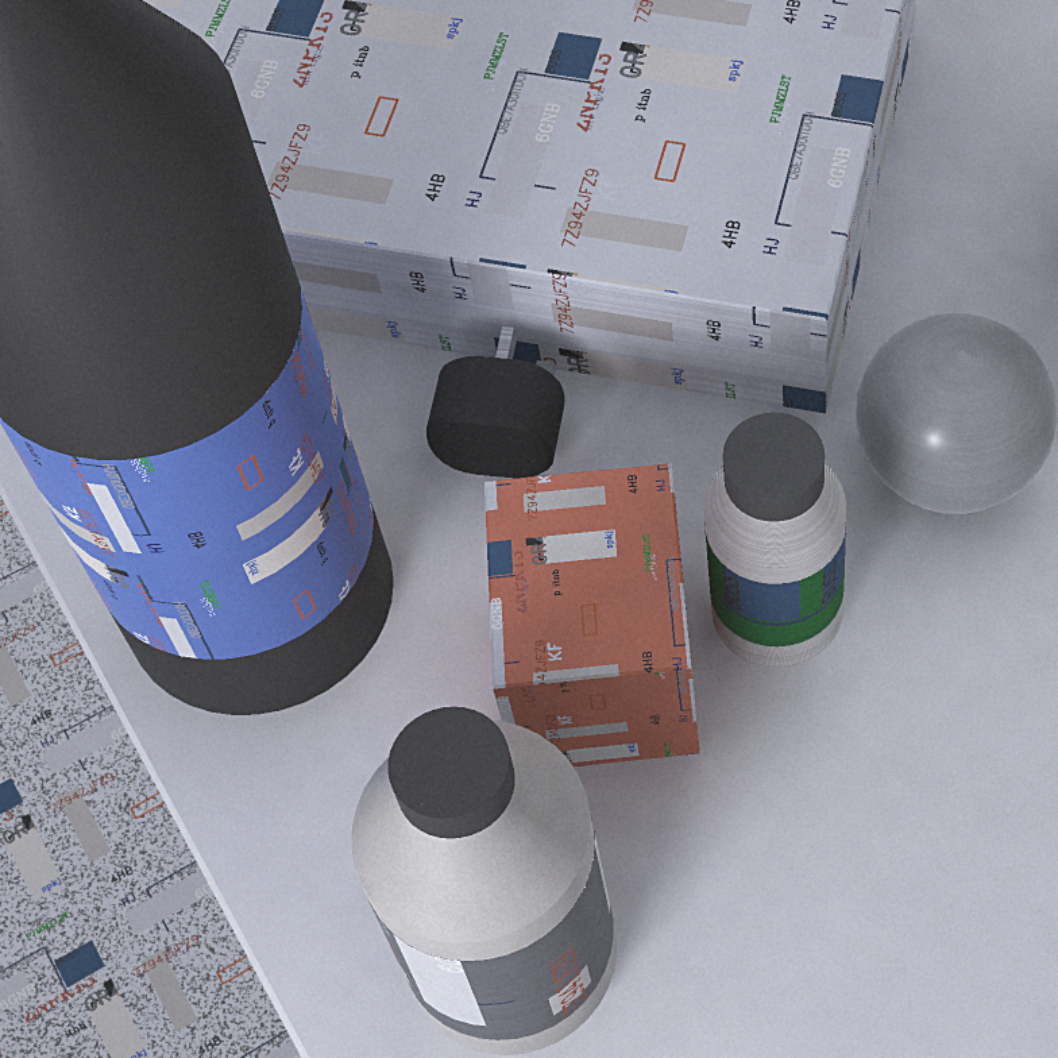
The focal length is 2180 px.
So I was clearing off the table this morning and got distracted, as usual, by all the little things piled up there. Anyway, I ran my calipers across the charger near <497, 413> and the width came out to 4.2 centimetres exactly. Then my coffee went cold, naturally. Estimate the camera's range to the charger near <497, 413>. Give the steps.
Actual span: about 4.2 cm, as given
Opposite edges: (437, 389), (561, 414)
Apparent span = sqrt((561 - 437)^2 + (414 - 389)^2) = 126 px
Depth = focal length * actual span / apparent span = 2180 * 4.2 / 126 = 72.7 cm
